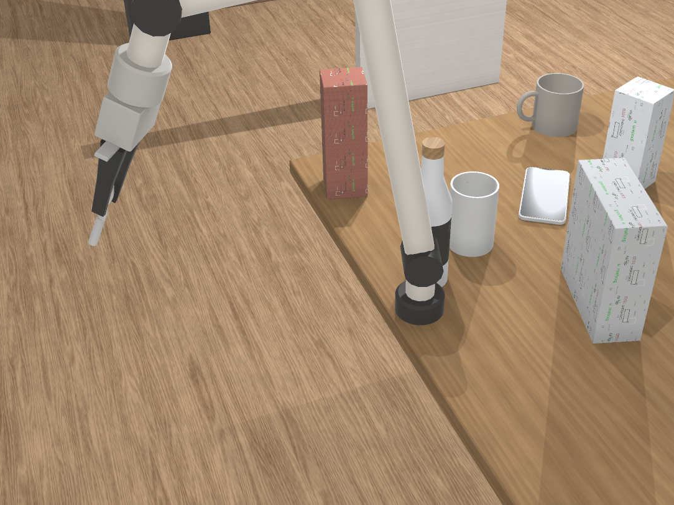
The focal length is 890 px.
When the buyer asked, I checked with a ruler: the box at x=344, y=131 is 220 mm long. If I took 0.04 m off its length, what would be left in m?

0.18 m

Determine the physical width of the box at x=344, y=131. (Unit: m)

0.07 m

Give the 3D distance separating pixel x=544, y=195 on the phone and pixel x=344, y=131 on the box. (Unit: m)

0.36 m

